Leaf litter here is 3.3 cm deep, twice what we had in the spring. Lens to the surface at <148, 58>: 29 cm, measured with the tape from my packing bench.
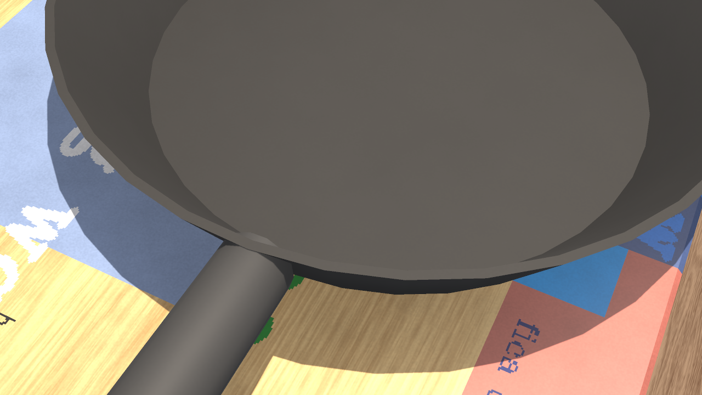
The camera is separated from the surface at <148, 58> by 29 cm.
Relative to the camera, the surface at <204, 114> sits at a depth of 27.7 cm.
